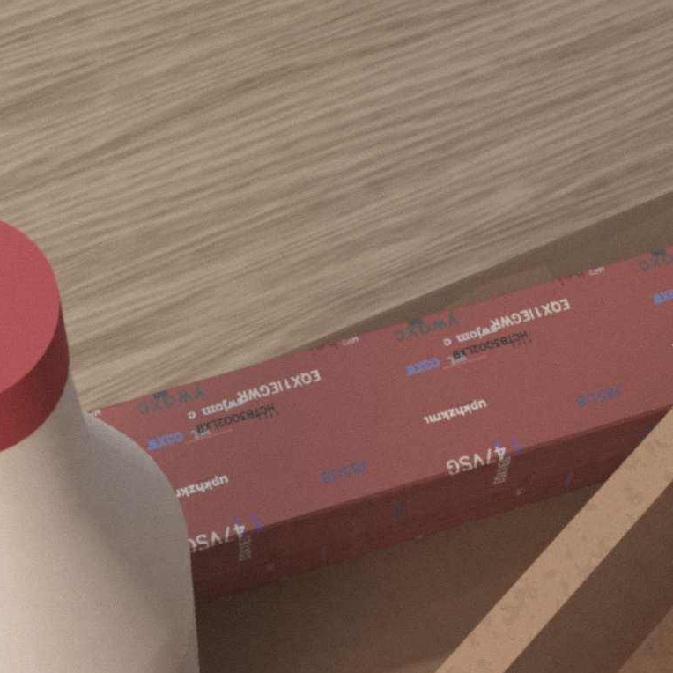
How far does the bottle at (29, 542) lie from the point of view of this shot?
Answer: 30.9 cm.
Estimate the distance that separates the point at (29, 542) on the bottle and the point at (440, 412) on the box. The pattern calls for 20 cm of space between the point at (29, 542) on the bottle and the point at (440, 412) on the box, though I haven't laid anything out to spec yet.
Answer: 18.8 cm.
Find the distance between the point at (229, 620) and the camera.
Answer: 49.5 cm.
